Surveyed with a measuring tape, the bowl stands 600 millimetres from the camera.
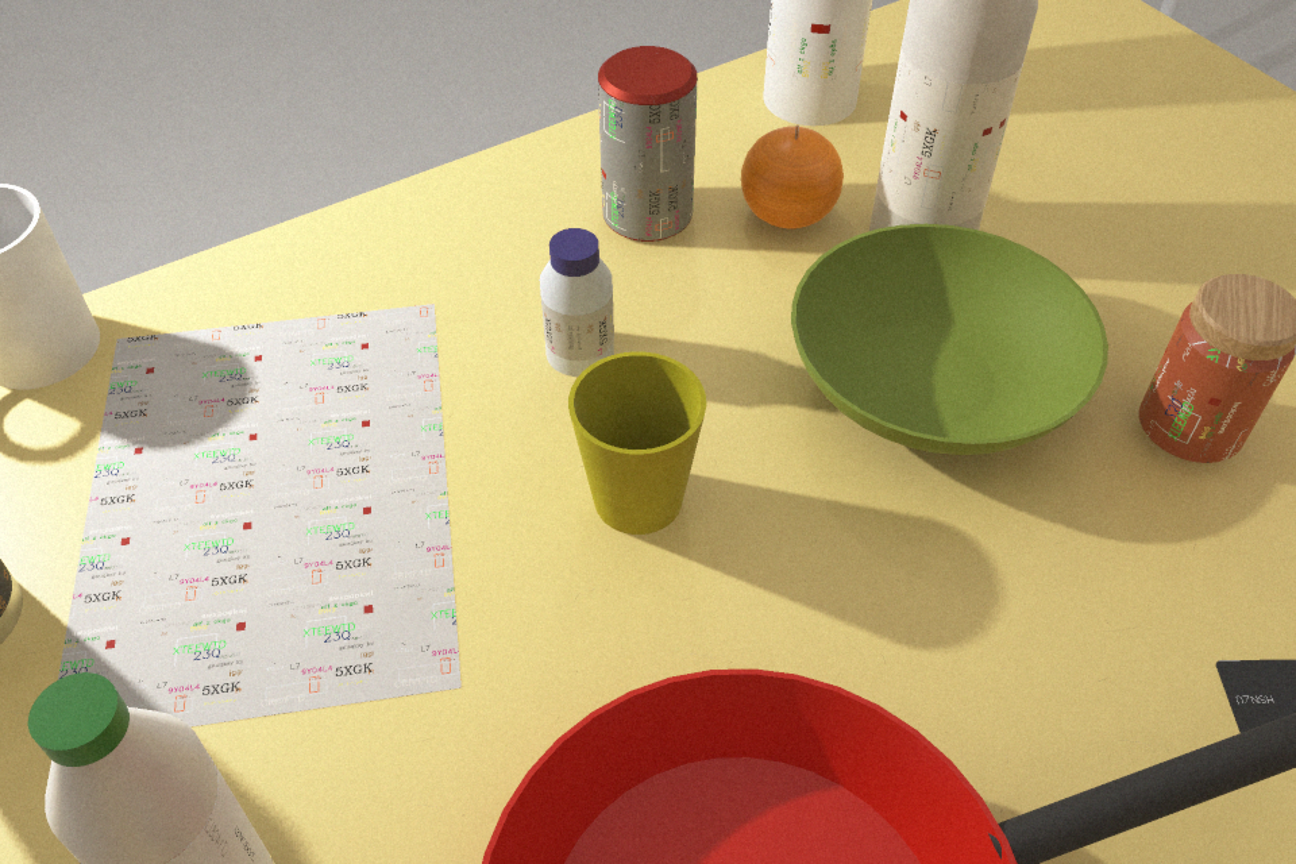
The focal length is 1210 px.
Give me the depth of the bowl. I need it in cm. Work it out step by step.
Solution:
Distance ≈ 60.0 cm (from the question)
There's nothing to calculate: the depth is 60.0 cm.
